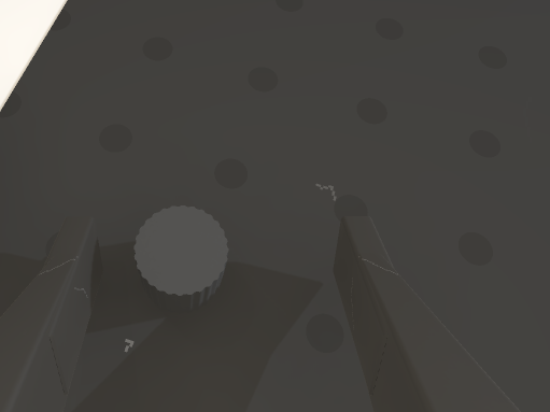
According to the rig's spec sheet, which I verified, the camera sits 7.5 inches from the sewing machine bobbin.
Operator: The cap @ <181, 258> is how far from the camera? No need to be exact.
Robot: about 5 inches
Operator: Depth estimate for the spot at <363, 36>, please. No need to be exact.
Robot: about 7 inches
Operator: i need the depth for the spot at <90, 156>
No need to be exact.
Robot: about 6 inches
